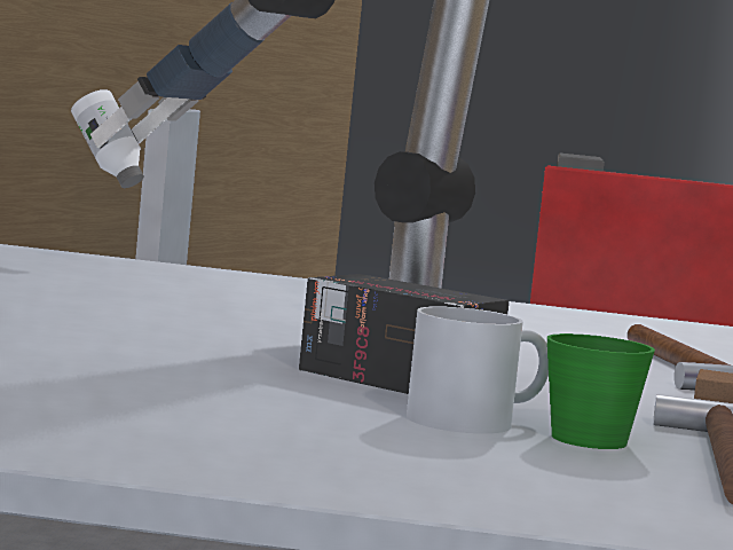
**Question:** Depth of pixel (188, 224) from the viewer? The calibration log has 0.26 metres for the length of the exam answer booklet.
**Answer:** Approximately 4.98 metres.

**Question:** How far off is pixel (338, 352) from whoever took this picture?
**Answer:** Approximately 1.53 metres.

